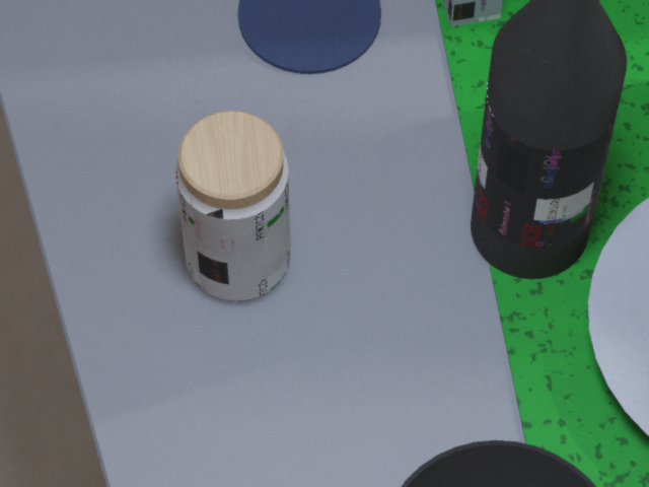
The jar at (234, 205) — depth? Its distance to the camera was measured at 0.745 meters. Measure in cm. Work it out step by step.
Depth ≈ 74.5 cm, as given
There's nothing to calculate: the depth is 74.5 cm.
